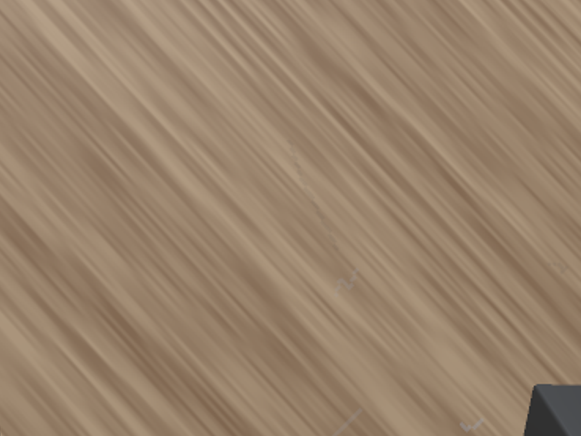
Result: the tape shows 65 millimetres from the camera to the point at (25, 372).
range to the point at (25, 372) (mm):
65
